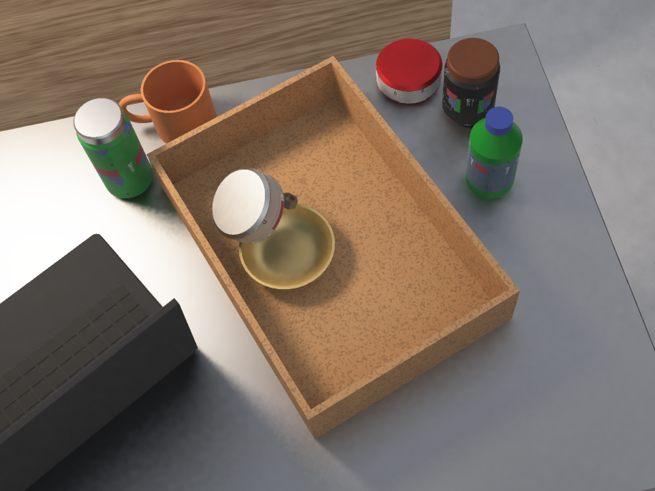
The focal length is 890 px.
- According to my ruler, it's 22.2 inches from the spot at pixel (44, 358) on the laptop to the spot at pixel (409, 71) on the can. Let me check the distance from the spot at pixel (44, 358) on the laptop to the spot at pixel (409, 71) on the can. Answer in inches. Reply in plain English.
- 22.2 inches
